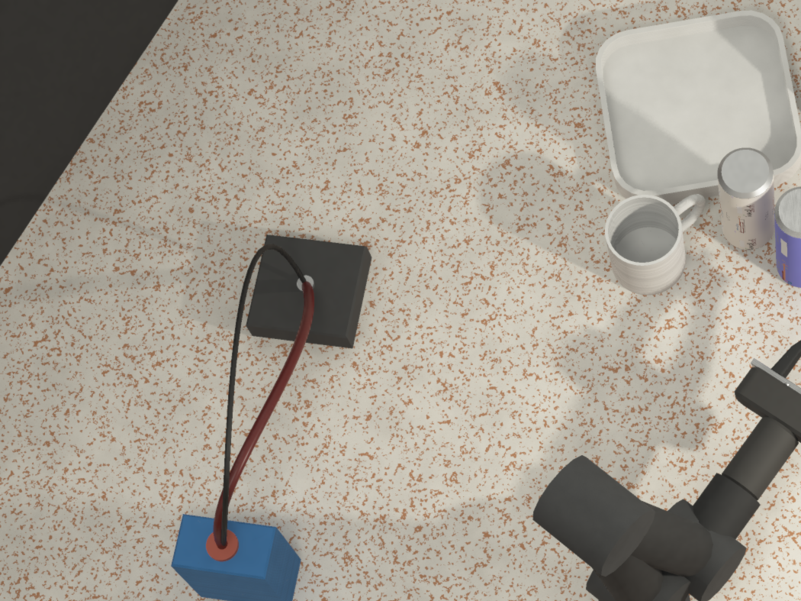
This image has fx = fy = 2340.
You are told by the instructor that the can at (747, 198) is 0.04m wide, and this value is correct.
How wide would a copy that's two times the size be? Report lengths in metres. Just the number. 0.08
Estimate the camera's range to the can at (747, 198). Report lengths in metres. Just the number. 1.72
